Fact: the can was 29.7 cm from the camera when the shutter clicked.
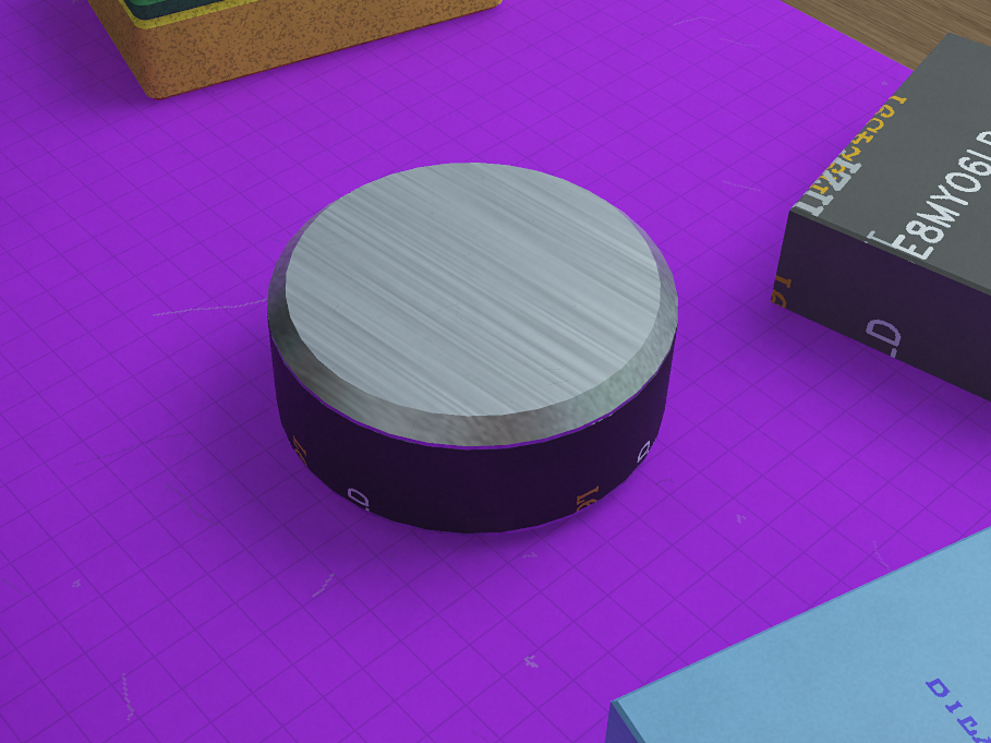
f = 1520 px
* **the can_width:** 8 cm
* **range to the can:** 29.7 cm
